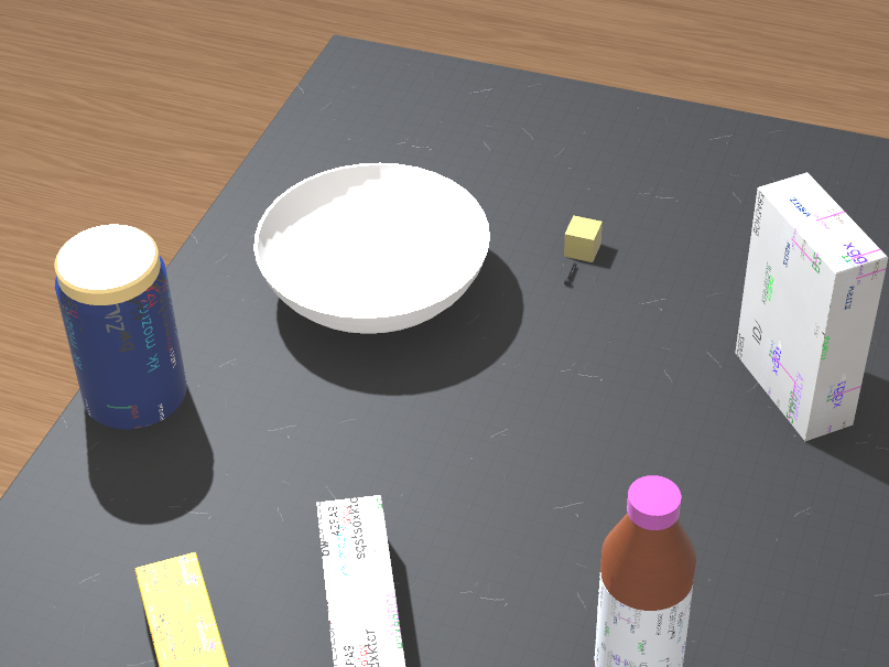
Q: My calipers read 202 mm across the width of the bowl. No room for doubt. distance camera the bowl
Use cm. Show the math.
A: Actual span ~ 20.2 cm (as stated)
Edge pixels: (253, 248), (487, 248)
Apparent span = 487 - 253 = 234 px
Focal length ~ 1690 px
Distance = focal length * actual span / apparent span = 1690 * 20.2 / 234 = 145.9 cm
